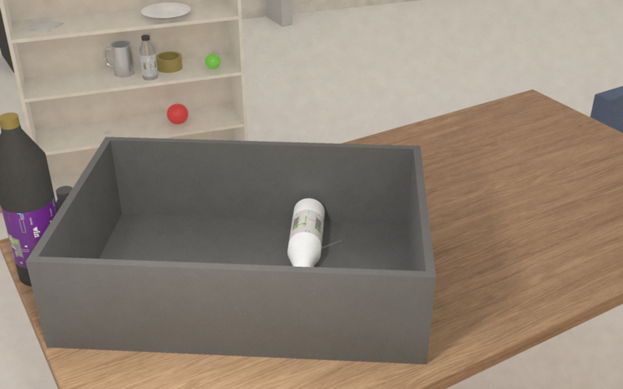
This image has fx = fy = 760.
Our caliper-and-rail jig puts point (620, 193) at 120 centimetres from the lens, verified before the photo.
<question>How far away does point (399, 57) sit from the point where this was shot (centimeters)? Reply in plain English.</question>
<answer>The camera is 310 centimetres from point (399, 57).</answer>
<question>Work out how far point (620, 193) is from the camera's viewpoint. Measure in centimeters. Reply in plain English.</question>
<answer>The depth is 120 centimetres.</answer>
